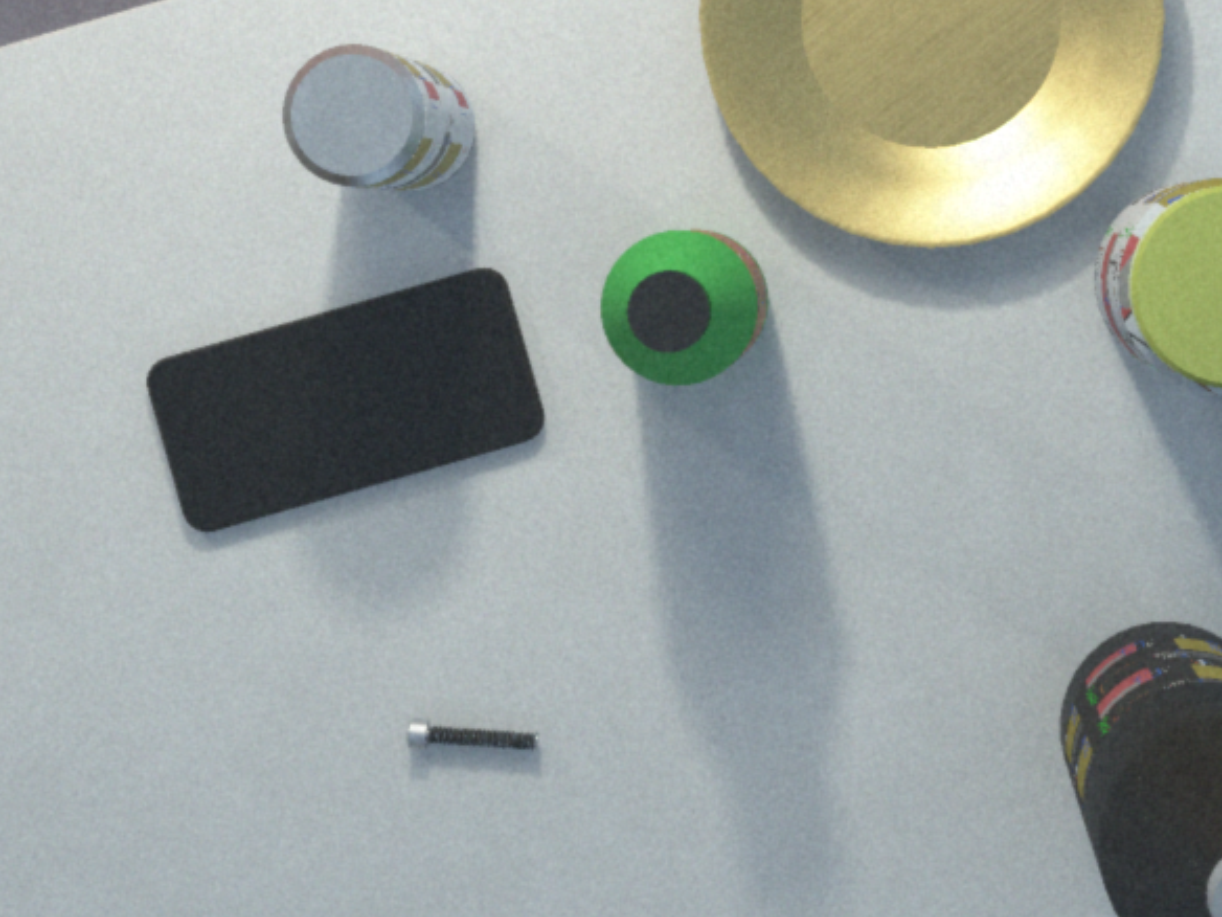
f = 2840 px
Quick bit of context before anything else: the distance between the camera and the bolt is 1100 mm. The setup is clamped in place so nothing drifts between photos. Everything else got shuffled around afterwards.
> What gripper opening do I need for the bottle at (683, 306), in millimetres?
59
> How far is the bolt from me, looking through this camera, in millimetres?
1100
